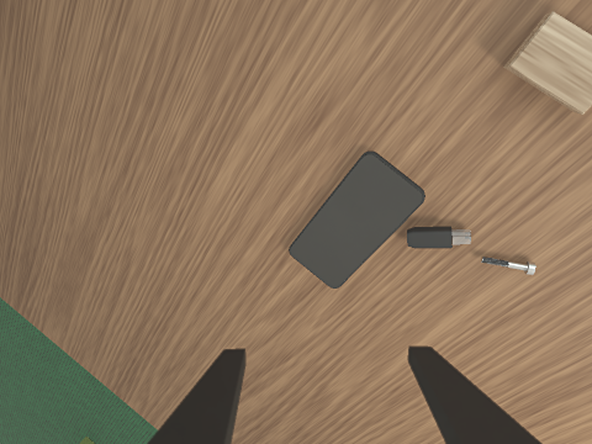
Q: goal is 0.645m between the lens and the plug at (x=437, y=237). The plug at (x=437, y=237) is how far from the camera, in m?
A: 0.317m
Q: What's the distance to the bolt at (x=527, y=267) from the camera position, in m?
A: 0.306m
